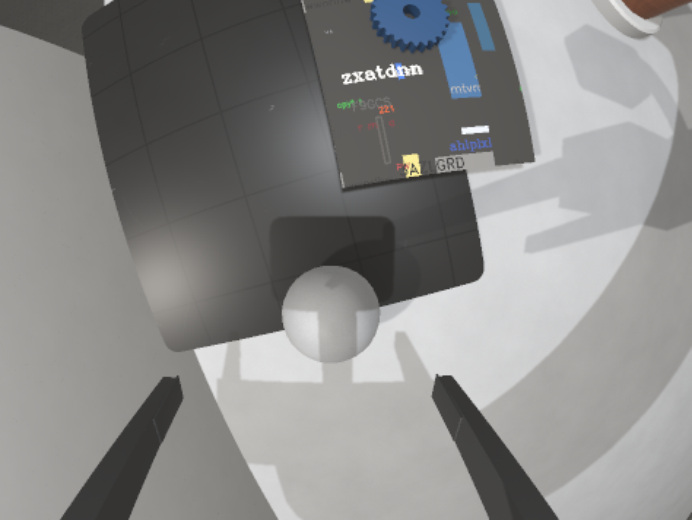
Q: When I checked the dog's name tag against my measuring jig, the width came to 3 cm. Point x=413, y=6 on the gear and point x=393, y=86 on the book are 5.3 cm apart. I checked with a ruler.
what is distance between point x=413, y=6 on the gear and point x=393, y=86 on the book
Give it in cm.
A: 5.3 cm
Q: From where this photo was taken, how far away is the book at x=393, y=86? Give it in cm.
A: 18 cm from the camera.
